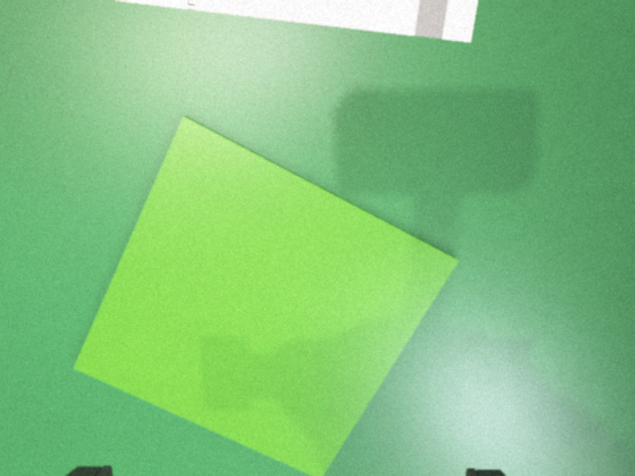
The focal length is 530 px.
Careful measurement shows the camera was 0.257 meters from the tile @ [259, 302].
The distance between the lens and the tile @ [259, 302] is 0.257 meters.
